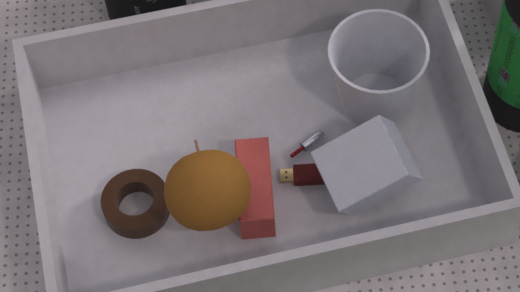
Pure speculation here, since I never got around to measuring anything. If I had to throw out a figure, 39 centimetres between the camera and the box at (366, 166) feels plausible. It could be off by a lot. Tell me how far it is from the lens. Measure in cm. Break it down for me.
Real span ≈ 7.6 cm
Opposite edges: (326, 186), (405, 144)
Span in pixels = sqrt((405 - 326)^2 + (186 - 144)^2) = 89 px
Focal length ≈ 1160 px
Depth = focal length * real span / span in pixels = 1160 * 7.6 / 89 = 99.1 cm
